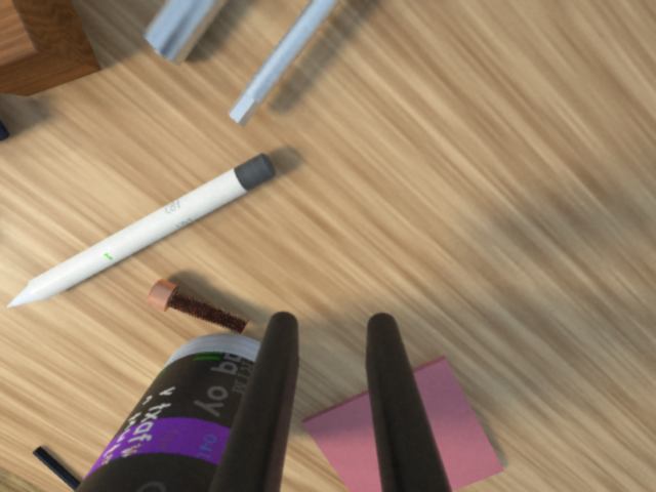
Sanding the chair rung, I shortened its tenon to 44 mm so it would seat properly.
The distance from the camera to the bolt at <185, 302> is 152 mm.
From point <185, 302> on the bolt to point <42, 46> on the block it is 98 mm.
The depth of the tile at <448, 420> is 177 mm.
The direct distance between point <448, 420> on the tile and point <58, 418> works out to 196 mm.
